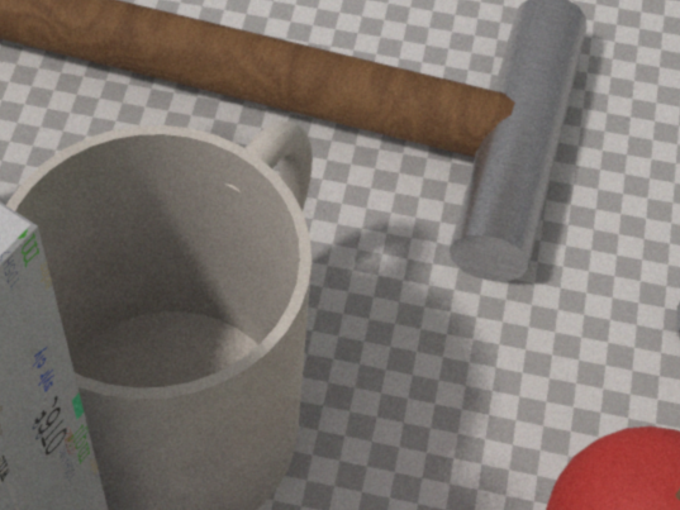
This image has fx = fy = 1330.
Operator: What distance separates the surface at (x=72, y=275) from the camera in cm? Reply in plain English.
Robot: The surface at (x=72, y=275) sits 39.7 centimeters from the camera.
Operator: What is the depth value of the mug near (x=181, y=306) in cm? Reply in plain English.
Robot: The z-distance from the camera to the mug near (x=181, y=306) is 43.9 centimeters.
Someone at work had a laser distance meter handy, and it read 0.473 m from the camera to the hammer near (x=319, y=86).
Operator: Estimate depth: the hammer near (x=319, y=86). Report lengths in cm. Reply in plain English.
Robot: The camera depth at the hammer near (x=319, y=86) is 47.3 centimeters.
